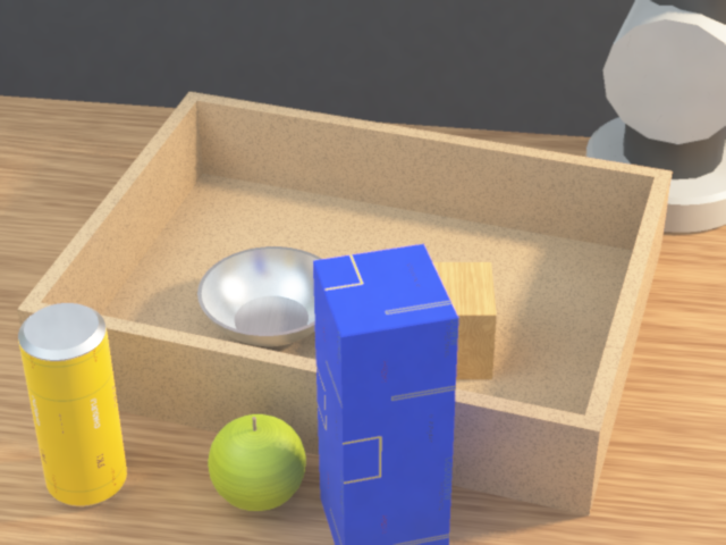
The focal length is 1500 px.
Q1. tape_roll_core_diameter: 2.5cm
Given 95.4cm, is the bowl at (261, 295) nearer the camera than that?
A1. No

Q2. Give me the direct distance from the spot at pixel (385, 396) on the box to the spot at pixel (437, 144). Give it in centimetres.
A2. ~38.7cm

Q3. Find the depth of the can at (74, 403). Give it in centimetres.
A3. ~91.6cm

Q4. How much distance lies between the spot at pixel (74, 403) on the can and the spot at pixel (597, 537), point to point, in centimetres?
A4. ~33.9cm

